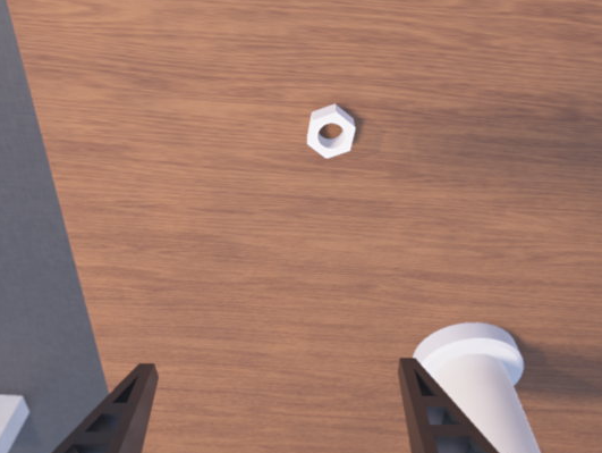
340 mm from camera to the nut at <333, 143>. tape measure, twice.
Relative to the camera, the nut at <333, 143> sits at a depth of 340 mm.
